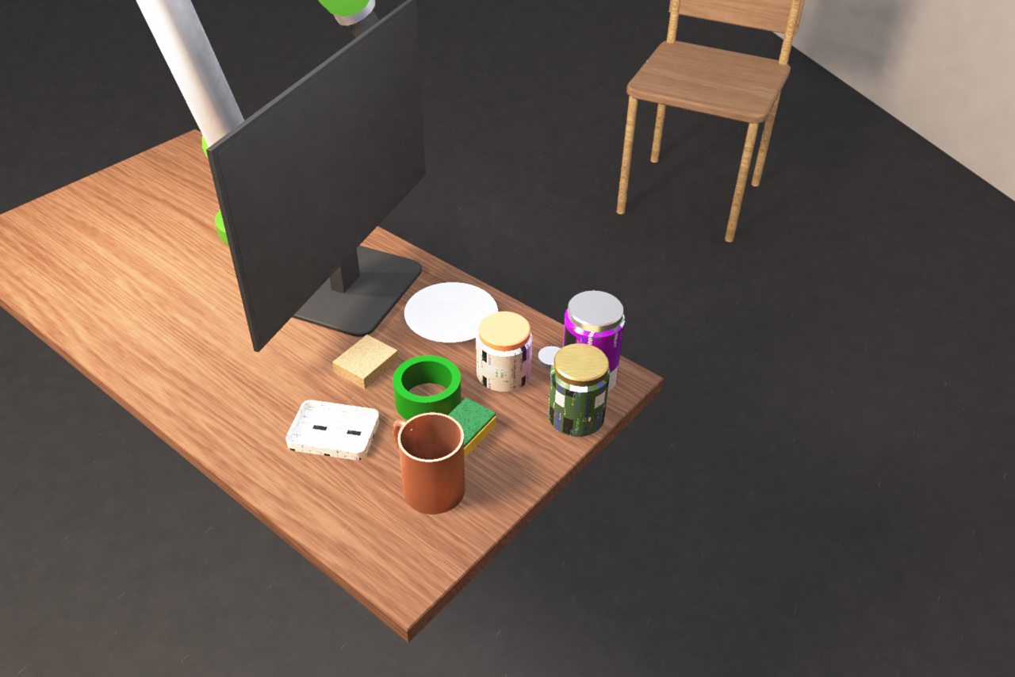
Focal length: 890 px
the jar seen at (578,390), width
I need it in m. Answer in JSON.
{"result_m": 0.08}
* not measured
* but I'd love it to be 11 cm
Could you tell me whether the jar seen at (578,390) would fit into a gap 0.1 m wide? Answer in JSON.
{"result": true}
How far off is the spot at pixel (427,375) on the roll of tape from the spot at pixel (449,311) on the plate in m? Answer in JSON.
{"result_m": 0.17}
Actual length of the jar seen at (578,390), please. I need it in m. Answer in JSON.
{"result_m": 0.14}
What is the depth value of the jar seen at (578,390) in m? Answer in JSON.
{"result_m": 1.25}
